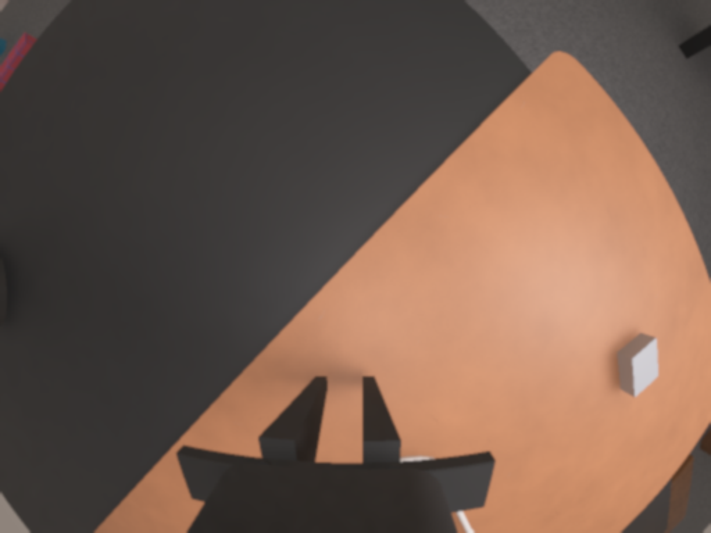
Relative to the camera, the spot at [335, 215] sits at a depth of 15cm.
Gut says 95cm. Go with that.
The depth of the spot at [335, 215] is 15cm.
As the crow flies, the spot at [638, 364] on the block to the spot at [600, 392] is 3cm.
